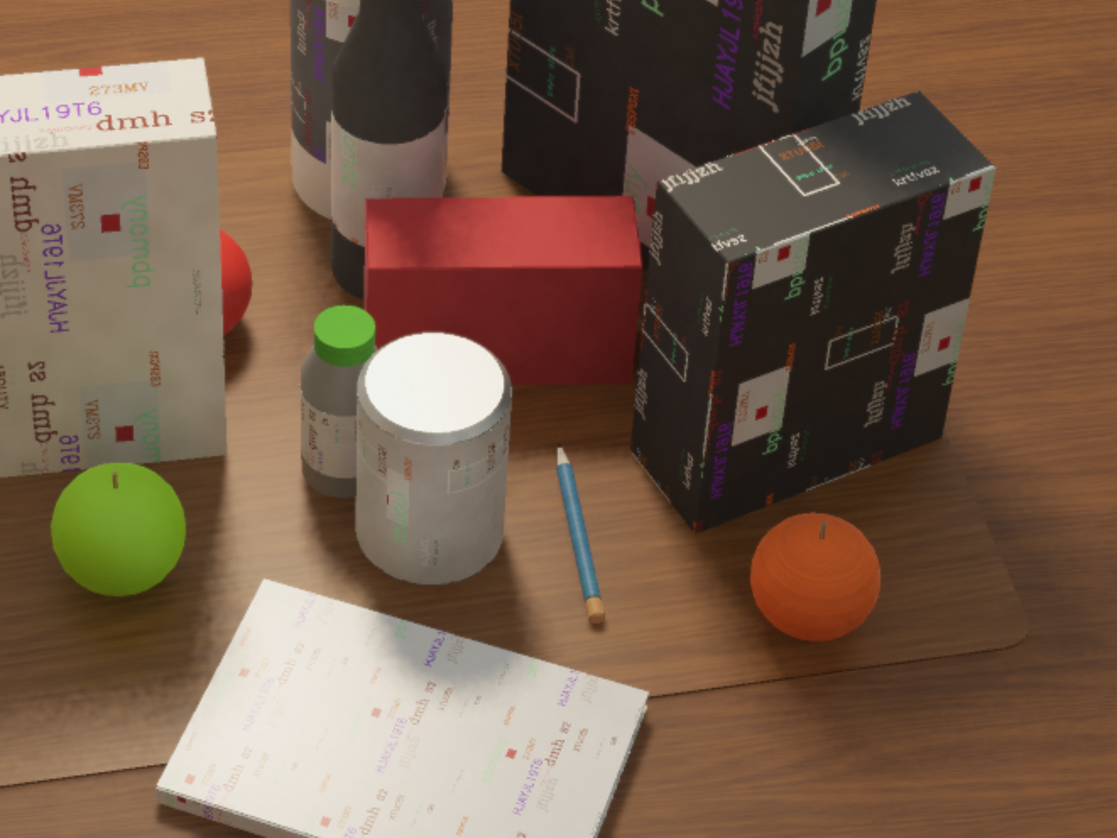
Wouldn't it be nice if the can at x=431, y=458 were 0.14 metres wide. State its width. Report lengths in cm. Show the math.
Depth ≈ 146.4 cm
Edge pixels: (357, 459), (507, 459)
Apparent span = 507 − 357 = 150 px
Focal length ≈ 3040 px
Real span = depth × apparent span ÷ focal length = 146.4 × 150 ÷ 3040 = 7.2 cm
